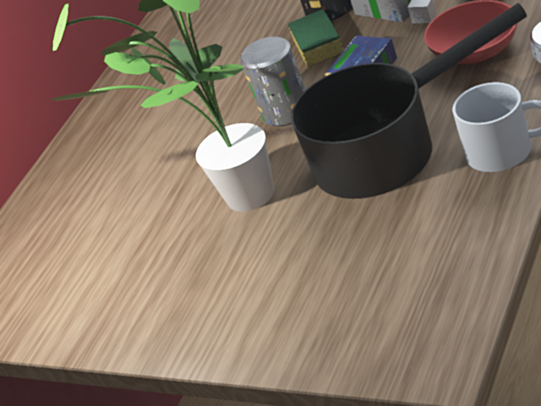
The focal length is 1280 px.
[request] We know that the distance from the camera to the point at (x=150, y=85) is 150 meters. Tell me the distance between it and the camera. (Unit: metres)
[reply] Roughly 2.04 meters. The 150 meters figure must have the wrong number or unit.
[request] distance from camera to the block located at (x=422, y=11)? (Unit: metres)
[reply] Looks like 1.92 meters.
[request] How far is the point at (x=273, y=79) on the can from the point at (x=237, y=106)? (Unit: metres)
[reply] Close to 0.14 meters.
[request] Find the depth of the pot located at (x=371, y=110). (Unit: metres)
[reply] Its depth is about 1.77 meters.
